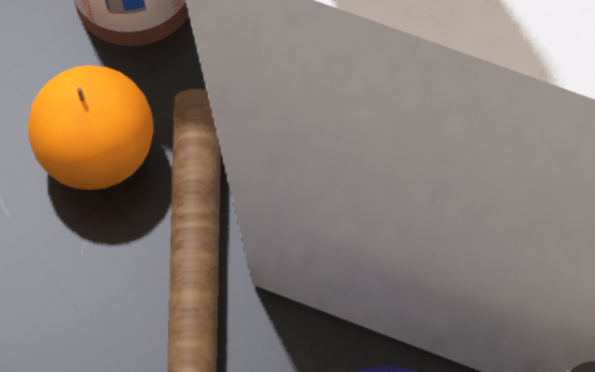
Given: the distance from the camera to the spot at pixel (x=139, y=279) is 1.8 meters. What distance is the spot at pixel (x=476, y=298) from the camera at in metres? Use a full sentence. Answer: The scene depth at the spot at pixel (x=476, y=298) is 1.68 meters.
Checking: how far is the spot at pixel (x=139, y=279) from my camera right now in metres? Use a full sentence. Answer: Relative to the camera, the spot at pixel (x=139, y=279) sits at a depth of 1.8 meters.
